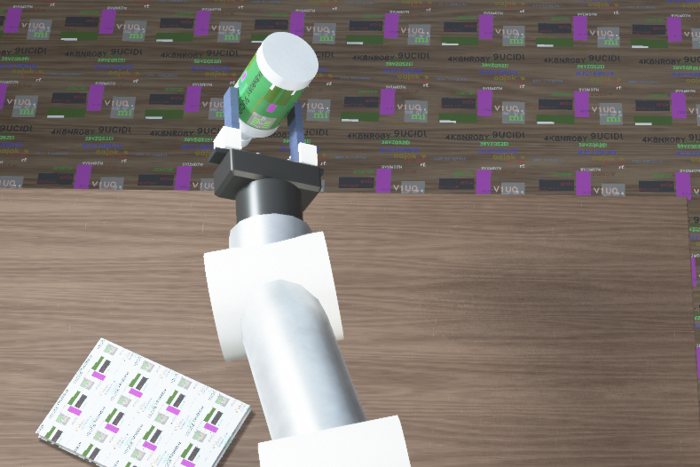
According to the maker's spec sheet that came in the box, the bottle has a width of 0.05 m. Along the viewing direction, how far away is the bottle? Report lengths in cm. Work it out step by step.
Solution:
Actual size ≈ 5.0 cm (given)
Edges: (243, 73), (292, 106)
Apparent size = √((292 − 243)² + (106 − 73)²) = 59 px
Focal length ≈ 1590 px
Distance = focal length × actual size ÷ apparent size = 1590 × 5.0 ÷ 59 = 134.7 cm
